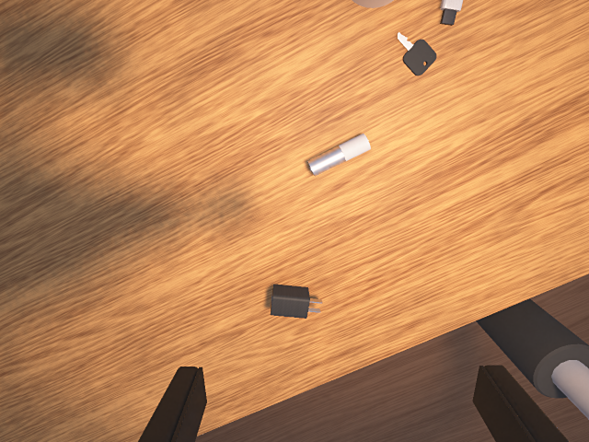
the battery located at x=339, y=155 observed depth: 35.4 centimetres.
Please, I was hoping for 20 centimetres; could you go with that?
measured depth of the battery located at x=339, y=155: 35.4 centimetres.
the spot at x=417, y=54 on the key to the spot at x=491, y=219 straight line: 20.6 centimetres.
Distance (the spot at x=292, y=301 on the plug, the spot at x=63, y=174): 28.4 centimetres.
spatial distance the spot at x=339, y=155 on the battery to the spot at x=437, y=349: 111.1 centimetres.
